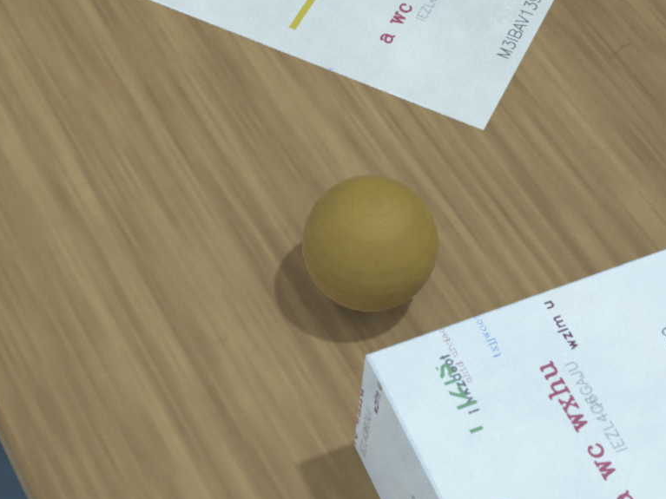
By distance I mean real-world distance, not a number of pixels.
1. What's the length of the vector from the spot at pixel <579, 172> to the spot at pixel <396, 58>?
Roughly 7.9 centimeters.
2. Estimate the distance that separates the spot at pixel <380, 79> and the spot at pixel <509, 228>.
Roughly 7.6 centimeters.
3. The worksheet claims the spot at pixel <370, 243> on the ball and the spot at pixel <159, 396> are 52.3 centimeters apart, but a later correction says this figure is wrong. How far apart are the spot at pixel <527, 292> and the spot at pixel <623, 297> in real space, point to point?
Roughly 6.7 centimeters.
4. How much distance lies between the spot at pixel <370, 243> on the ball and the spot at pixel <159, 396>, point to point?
Roughly 8 centimeters.
